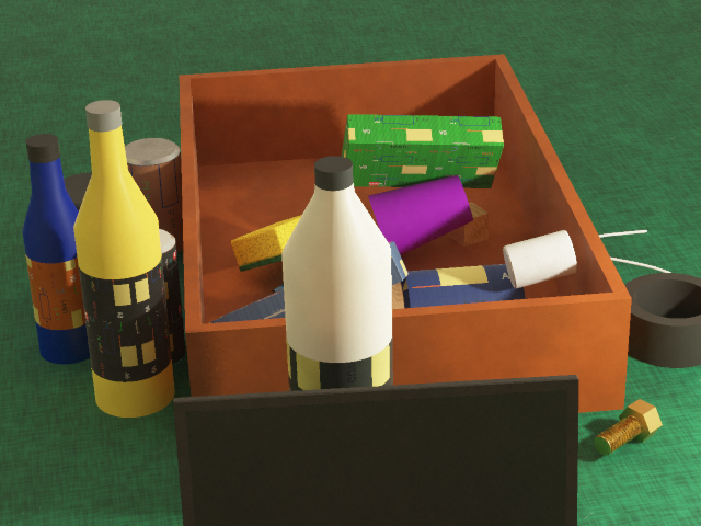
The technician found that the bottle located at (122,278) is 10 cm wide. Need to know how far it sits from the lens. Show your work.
Physical span = 10.0 cm (as stated)
Opposite edges: (78, 263), (160, 253)
Span in the image = √((160 − 78)² + (263 − 253)²) = 83 px
Focal length ≈ 1560 px
Depth = focal length × physical span / span in the image = 1560 × 10.0 / 83 = 188.0 cm
